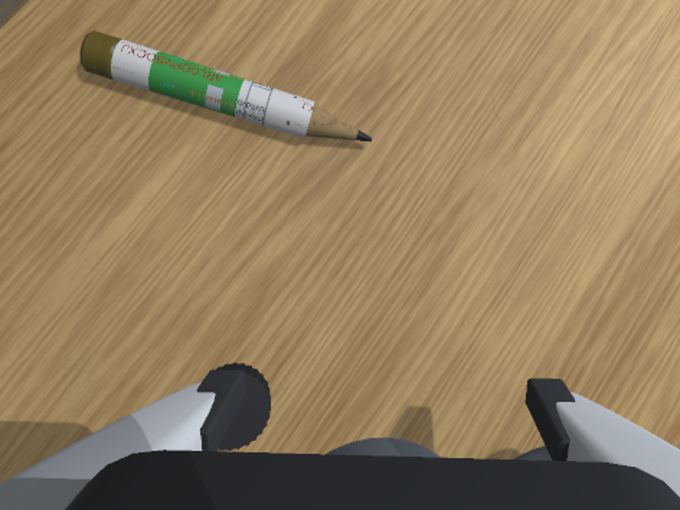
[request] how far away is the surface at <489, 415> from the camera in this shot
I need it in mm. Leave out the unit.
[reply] 179
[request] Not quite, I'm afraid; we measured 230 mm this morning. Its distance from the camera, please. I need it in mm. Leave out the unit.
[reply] 230
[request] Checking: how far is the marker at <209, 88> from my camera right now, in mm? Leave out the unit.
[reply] 201
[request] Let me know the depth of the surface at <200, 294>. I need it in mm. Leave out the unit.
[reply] 213
